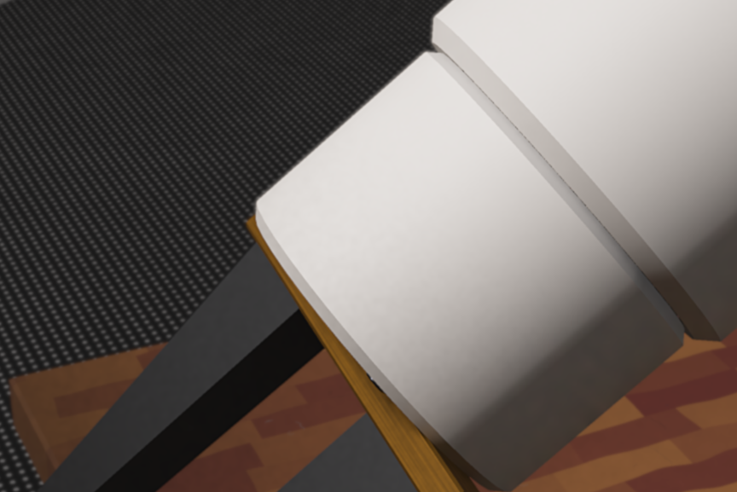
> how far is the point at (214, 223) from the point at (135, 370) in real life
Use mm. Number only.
1419
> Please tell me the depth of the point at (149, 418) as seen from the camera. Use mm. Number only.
309
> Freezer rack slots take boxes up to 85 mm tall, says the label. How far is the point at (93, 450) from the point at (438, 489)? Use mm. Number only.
82
